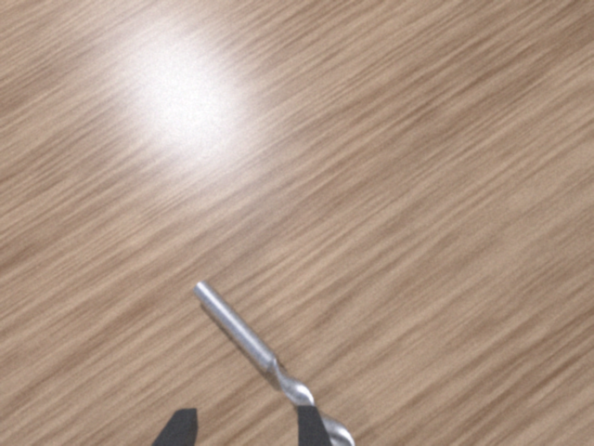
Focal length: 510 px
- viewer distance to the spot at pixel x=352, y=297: 12 centimetres
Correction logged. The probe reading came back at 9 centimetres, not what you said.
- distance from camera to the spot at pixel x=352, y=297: 9 centimetres
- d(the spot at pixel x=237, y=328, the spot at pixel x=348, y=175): 4 centimetres
